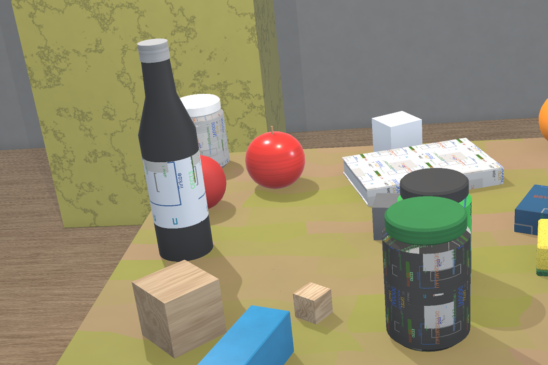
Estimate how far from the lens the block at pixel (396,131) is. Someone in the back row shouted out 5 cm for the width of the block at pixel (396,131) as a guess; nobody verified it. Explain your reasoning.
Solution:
Physical size ≈ 6.7 cm
Opposite edges: (372, 134), (421, 126)
Size in the image = √((421 − 372)² + (134 − 126)²) = 50 px
Focal length ≈ 820 px
Depth = focal length × physical size ÷ size in the image = 820 × 6.7 ÷ 50 = 109.9 cm
